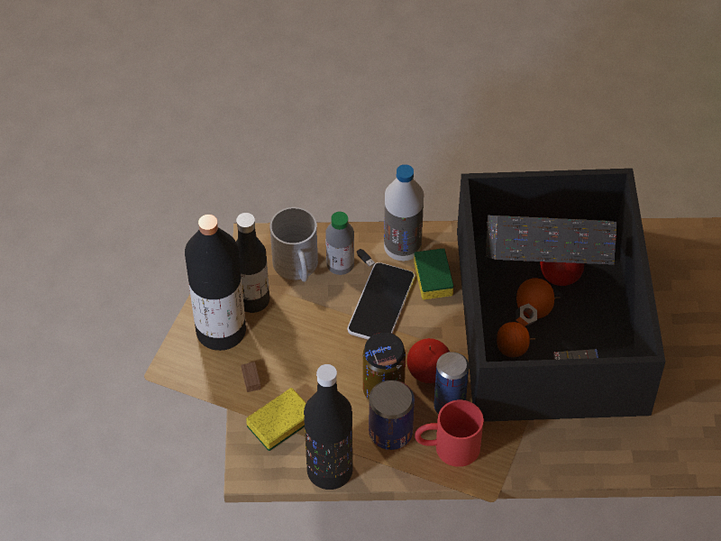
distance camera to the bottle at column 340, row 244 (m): 3
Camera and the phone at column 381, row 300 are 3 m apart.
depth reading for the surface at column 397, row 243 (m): 3
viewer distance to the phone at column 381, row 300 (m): 3
